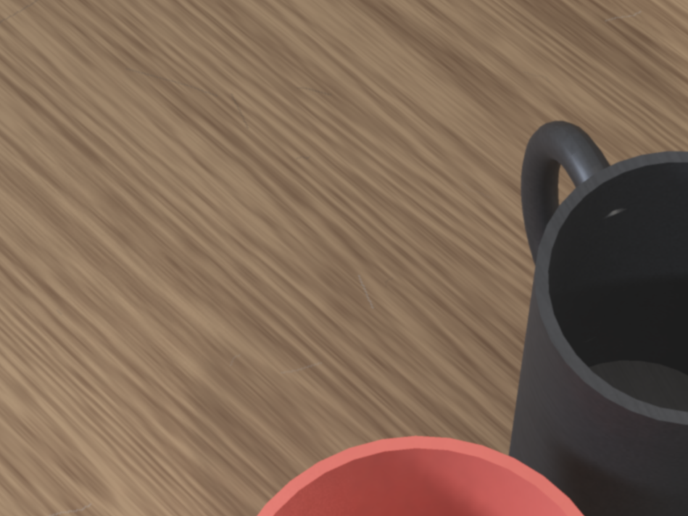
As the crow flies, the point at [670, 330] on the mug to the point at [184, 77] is 17 centimetres.
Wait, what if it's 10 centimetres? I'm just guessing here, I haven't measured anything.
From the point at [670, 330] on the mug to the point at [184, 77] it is 17 centimetres.
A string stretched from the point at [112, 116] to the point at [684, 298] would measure 19 centimetres.
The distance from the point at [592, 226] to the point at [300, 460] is 12 centimetres.
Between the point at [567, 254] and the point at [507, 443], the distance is 9 centimetres.
